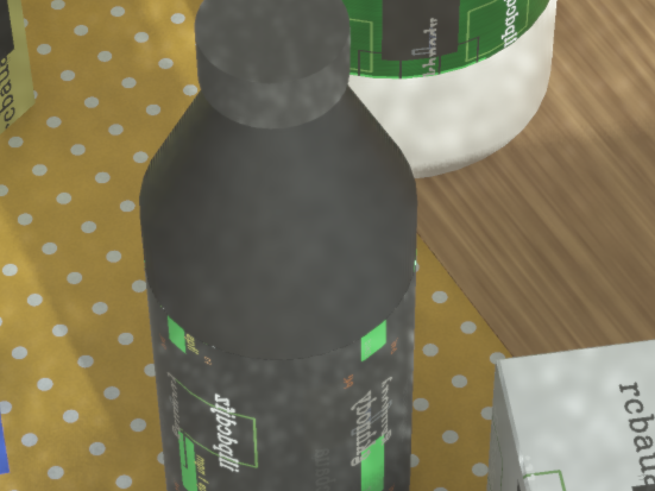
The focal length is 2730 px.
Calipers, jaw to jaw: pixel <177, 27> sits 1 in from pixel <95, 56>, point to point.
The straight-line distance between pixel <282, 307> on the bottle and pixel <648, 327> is 6.9 in.
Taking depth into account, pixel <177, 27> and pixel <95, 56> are 1 in apart.
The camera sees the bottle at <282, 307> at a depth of 22.3 in.
